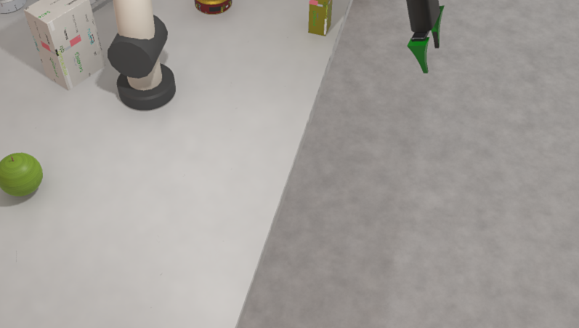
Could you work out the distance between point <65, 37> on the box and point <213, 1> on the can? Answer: Around 35.6 cm, point to point.
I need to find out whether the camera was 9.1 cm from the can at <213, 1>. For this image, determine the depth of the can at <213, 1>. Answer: The can at <213, 1> sits about 150.5 cm away.
